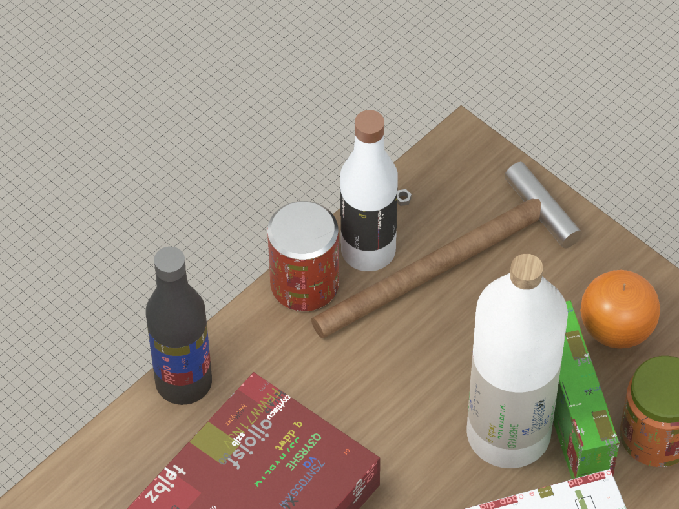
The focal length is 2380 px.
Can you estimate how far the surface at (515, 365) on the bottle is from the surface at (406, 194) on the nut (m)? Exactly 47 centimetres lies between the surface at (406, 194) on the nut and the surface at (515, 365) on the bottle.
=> 0.47m
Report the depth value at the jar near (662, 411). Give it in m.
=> ~2.72m
